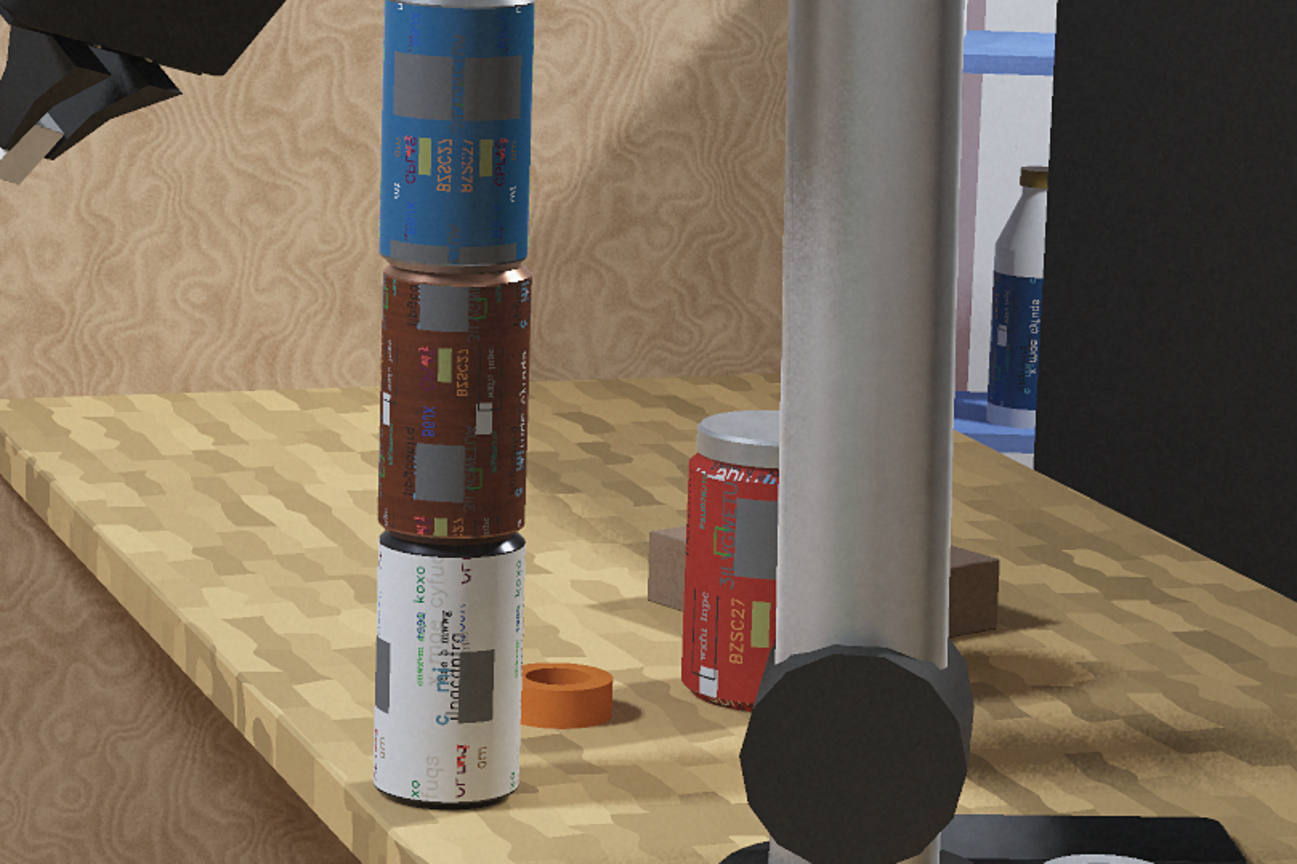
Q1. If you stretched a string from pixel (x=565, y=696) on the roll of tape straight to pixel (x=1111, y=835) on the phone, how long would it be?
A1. Around 0.3 m

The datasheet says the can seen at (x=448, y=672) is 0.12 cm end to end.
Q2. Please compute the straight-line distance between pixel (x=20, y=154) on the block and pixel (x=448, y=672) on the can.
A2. Around 0.34 m

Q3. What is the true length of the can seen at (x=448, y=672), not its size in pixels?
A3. About 0.12 m, going by the photo. Is 0.12 cm a typo?

